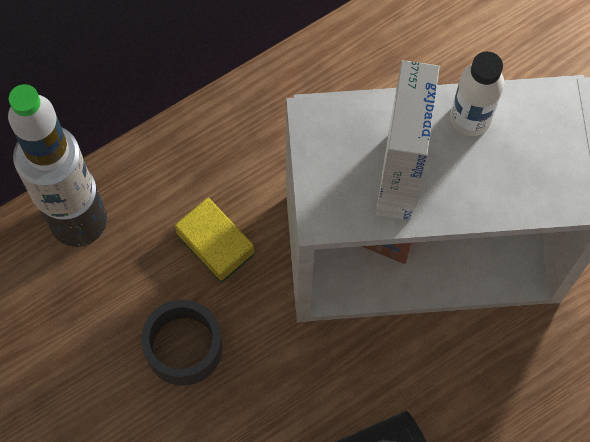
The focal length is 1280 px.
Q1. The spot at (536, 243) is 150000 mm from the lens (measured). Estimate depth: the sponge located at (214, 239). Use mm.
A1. 1594 mm

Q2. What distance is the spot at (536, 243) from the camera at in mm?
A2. I think there's been a mix-up: it looks like 1617 mm, not 150000 mm.

